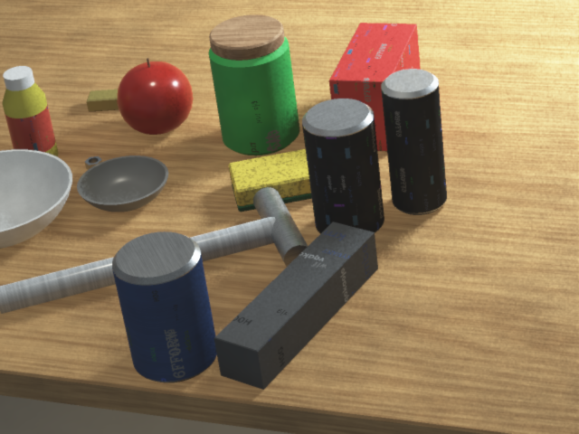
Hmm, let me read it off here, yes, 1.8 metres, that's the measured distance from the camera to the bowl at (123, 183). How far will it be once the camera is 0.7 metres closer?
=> 1.1 metres
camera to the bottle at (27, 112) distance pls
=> 1.8 metres
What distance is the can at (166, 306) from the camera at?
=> 1.4 metres
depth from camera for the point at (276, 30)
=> 1.8 metres
